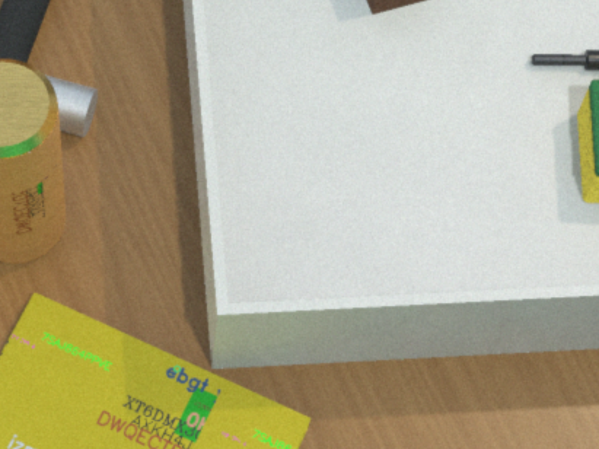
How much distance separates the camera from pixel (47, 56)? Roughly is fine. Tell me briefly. About 1.09 m from the camera.
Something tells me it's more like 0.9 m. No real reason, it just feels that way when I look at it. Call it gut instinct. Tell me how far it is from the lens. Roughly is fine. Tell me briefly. The depth is 1.09 m.
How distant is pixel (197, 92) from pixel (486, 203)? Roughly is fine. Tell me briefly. Estimated: 0.17 m.
